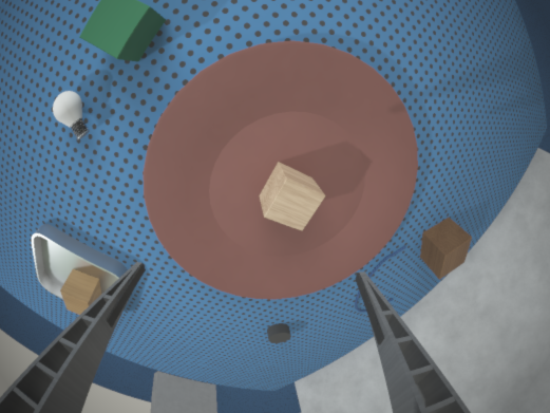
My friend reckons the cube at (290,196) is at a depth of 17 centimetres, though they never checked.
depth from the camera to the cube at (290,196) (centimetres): 18
